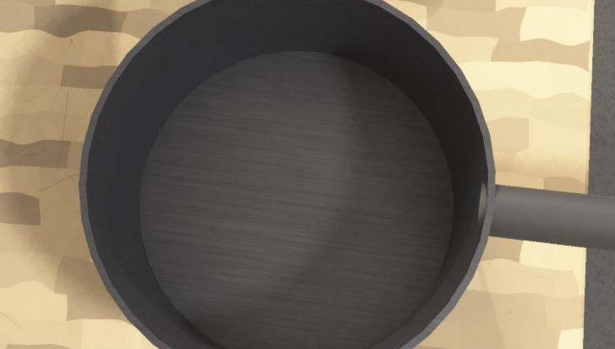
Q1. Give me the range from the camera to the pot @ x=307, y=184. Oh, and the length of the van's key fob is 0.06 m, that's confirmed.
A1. 0.46 m from the camera.

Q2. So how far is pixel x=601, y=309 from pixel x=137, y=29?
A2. It comes to 0.75 m.

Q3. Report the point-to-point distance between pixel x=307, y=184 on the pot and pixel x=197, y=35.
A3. Somewhere around 0.1 m.

